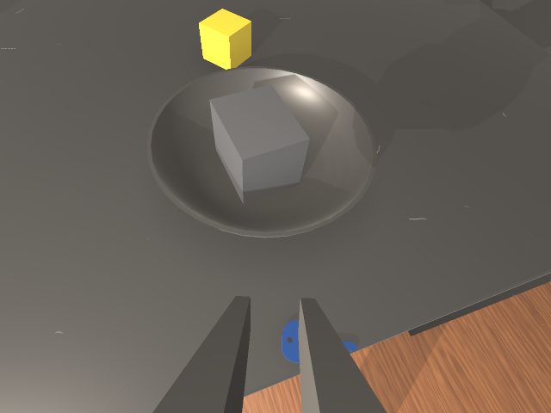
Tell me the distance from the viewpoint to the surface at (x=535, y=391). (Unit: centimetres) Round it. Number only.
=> 100
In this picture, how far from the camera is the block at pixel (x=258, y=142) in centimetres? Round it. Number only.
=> 22
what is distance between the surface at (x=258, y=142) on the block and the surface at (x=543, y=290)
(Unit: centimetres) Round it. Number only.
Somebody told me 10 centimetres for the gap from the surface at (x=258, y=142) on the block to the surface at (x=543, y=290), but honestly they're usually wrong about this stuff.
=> 146
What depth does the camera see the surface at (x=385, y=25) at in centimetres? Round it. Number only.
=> 44
